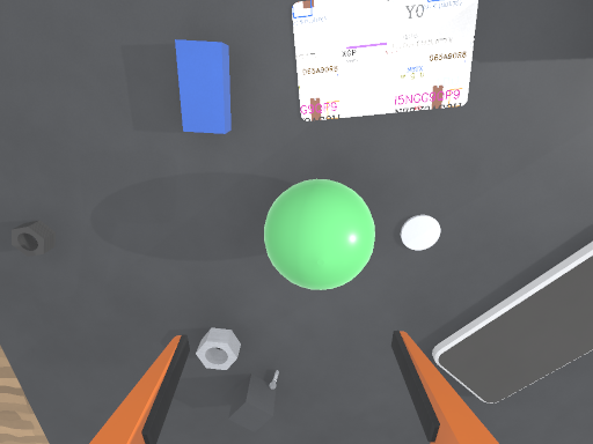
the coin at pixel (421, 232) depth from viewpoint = 193 millimeters.
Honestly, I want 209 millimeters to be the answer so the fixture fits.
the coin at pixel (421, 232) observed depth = 193 millimeters.
